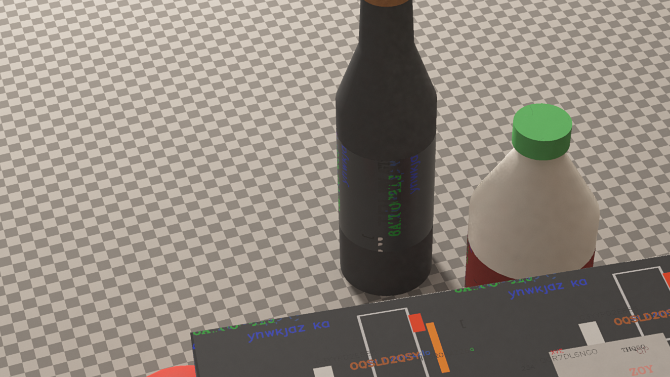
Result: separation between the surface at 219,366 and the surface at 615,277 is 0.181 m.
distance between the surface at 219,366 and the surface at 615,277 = 0.181 m
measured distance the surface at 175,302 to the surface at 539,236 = 0.353 m
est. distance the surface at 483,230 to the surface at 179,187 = 0.391 m
